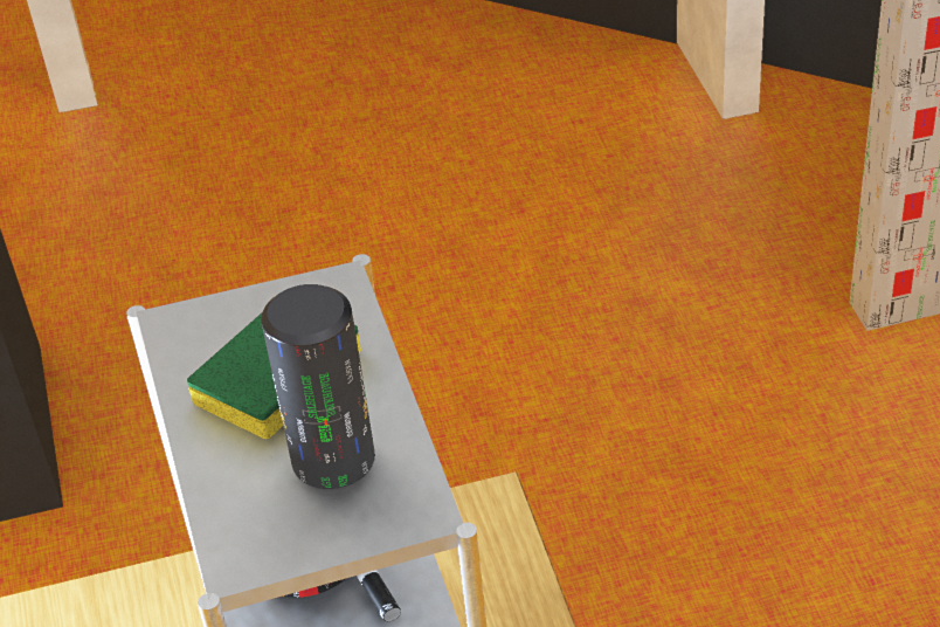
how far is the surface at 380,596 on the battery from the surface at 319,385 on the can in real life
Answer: About 10.1 inches.
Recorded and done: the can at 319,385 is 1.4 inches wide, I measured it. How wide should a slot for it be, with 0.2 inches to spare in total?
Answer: 1.6 inches.
